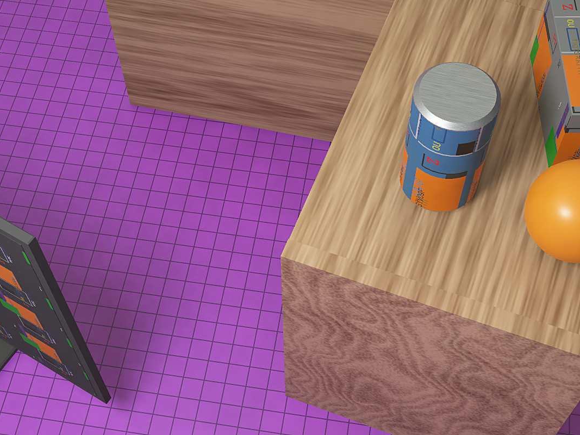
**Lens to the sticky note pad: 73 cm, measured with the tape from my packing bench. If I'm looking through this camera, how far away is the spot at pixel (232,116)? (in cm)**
123 cm.

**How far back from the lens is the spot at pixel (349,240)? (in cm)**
78.6 cm.

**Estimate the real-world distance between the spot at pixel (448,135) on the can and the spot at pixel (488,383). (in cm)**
24.8 cm.

